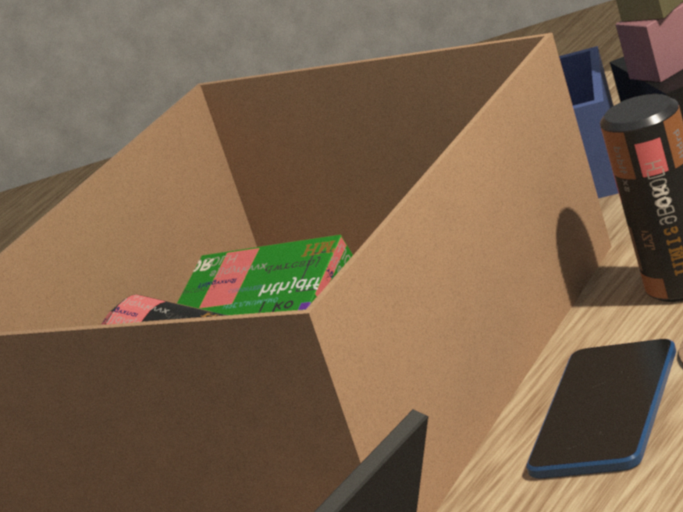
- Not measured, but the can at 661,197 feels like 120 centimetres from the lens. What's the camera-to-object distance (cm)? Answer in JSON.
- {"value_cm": 132.5}
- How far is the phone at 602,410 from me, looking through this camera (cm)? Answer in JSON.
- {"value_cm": 123.9}
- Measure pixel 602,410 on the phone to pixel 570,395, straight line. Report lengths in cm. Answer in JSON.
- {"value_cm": 3.5}
